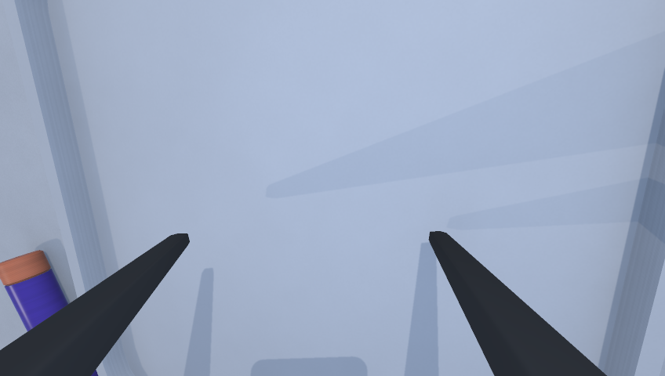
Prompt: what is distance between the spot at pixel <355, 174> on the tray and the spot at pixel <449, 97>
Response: Around 4 cm

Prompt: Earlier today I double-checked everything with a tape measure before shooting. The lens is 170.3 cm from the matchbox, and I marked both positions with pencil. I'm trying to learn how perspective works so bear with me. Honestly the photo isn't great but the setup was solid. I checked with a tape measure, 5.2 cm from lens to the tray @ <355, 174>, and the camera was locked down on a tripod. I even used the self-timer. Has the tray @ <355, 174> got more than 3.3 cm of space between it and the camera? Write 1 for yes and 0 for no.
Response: 1

